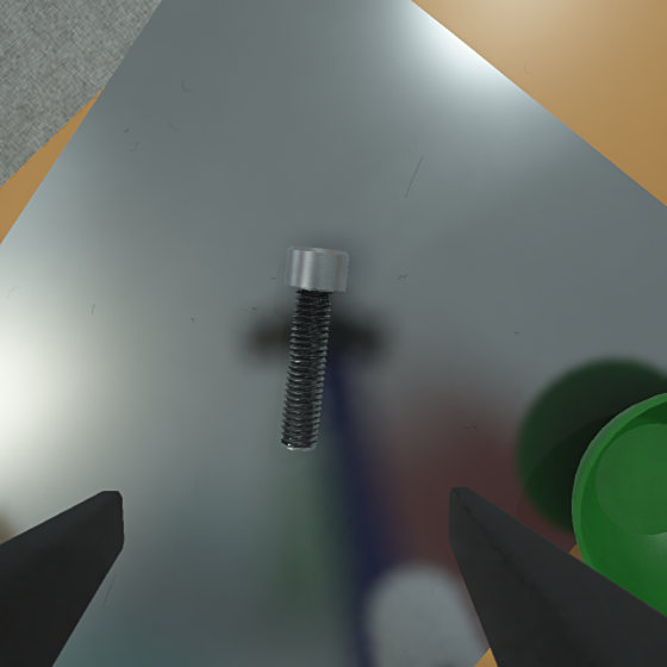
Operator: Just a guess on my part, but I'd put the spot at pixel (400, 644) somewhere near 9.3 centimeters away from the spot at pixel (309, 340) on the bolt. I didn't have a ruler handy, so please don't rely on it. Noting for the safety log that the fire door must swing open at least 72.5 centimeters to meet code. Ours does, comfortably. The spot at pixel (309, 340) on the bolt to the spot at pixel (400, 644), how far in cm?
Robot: 19 centimeters
